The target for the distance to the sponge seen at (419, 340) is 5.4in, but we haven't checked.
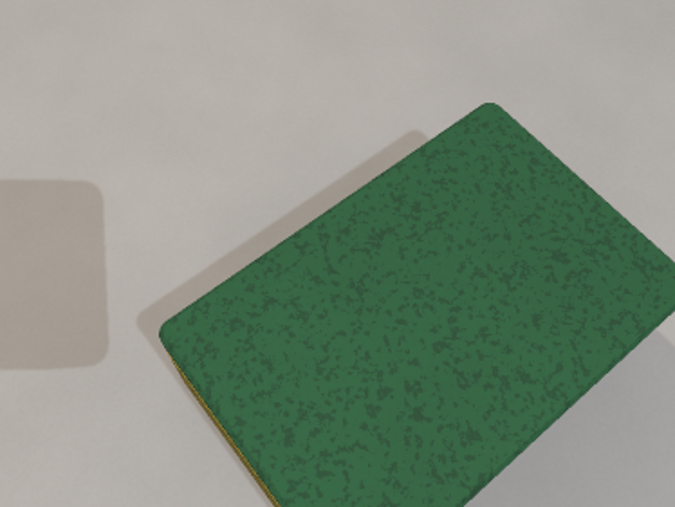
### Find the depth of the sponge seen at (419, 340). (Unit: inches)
4.8

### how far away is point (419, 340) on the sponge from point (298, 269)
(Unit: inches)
1.1

